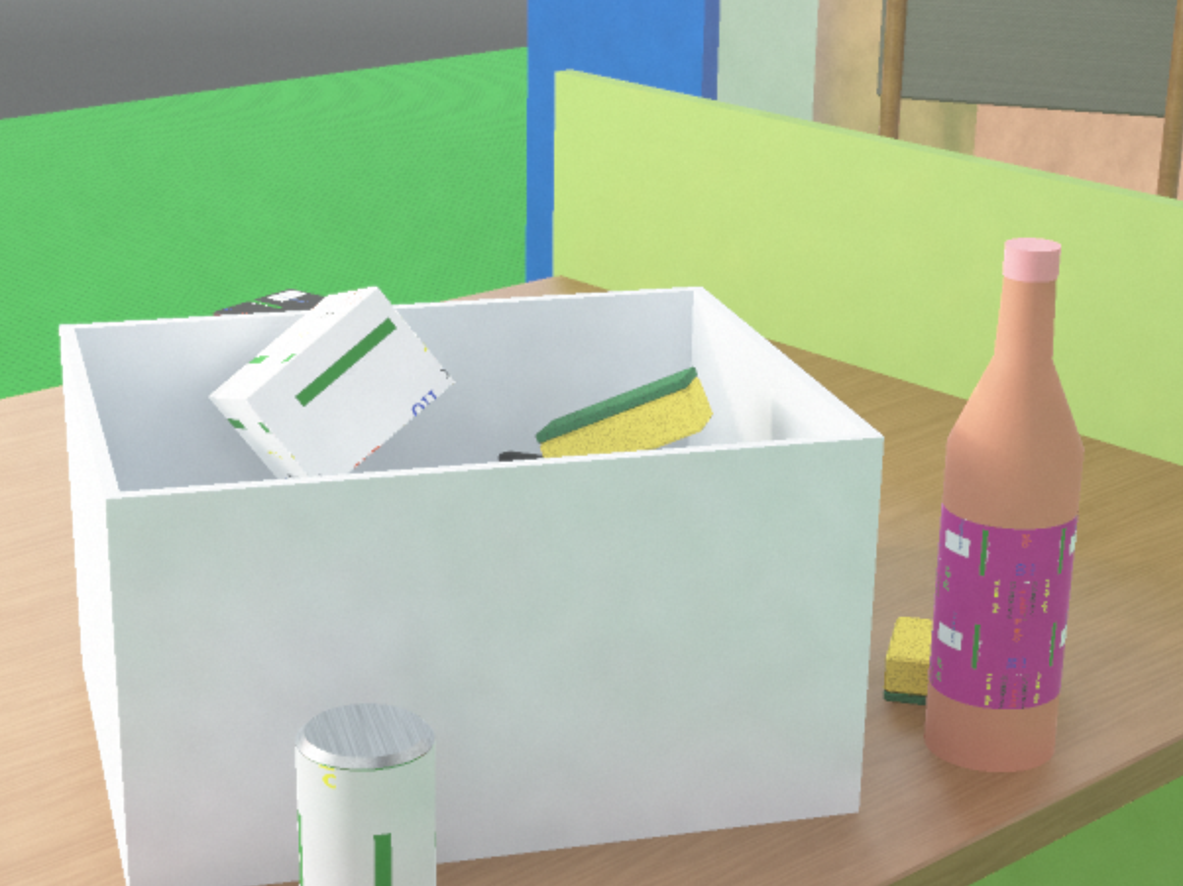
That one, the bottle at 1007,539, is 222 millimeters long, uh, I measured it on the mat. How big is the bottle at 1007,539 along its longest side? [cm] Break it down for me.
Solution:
Physical size = 22.2 cm (as stated)
There's nothing to calculate: the length is 22.2 cm.
